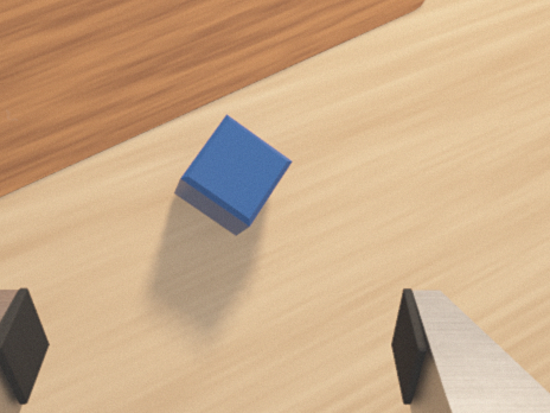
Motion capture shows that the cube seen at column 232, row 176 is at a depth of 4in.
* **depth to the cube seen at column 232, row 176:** 4in.
